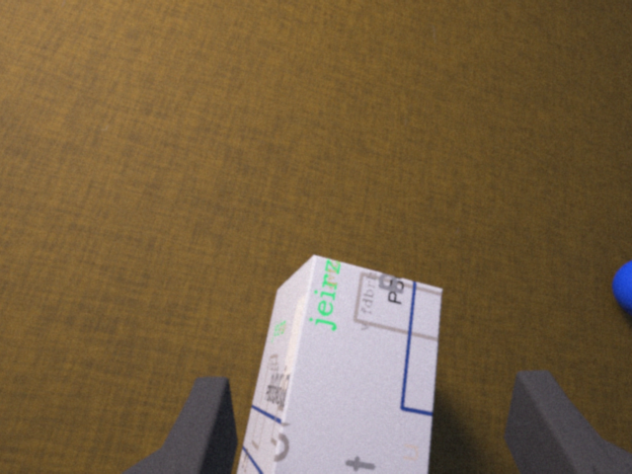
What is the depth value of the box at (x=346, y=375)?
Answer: 5.6 inches
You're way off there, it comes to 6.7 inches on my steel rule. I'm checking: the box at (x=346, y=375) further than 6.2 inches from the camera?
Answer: yes
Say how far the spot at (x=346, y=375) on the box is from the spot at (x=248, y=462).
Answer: 2.9 inches
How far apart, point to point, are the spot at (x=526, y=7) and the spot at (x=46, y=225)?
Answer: 17.9 inches
